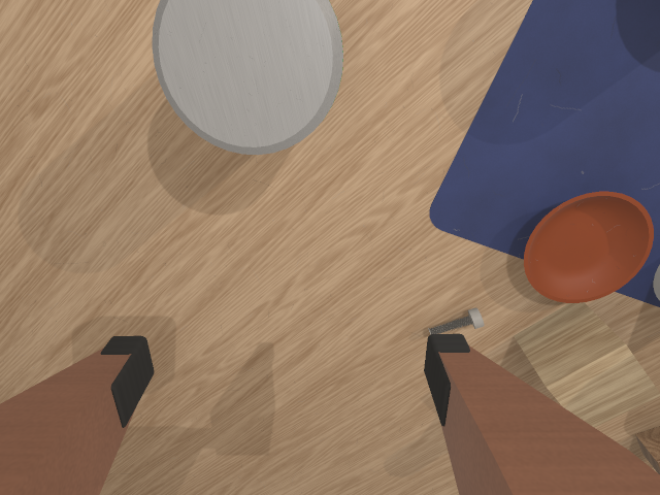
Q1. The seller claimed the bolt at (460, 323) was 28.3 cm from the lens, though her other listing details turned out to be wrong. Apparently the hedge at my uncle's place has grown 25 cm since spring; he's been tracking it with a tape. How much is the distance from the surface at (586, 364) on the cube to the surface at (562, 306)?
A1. The distance is about 5.8 cm.

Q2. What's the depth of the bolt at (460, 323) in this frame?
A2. Somewhere near 32.7 cm.

